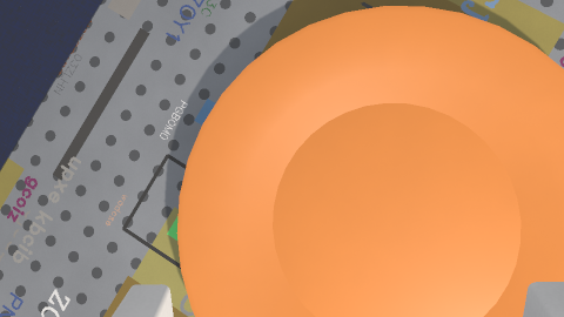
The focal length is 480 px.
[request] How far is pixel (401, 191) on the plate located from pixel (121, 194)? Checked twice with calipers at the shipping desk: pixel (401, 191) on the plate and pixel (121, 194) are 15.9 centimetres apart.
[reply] 15.9 centimetres
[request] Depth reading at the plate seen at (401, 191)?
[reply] 25.4 centimetres
